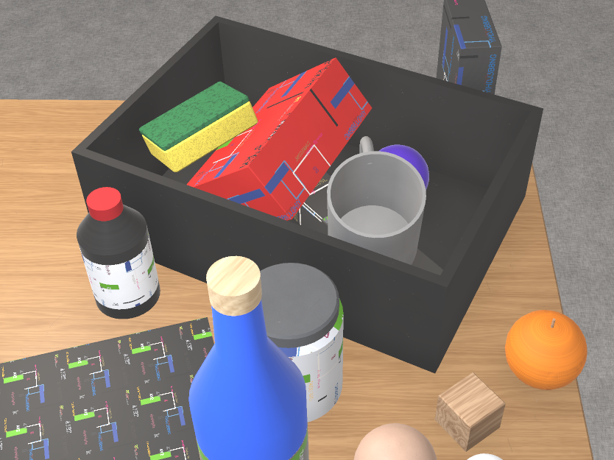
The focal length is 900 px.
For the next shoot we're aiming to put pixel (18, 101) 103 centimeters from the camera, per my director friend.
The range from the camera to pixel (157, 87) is 94 centimeters.
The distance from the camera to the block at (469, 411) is 74 centimeters.
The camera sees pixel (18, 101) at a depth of 111 centimeters.
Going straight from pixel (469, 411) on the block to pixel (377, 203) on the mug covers 23 centimeters.
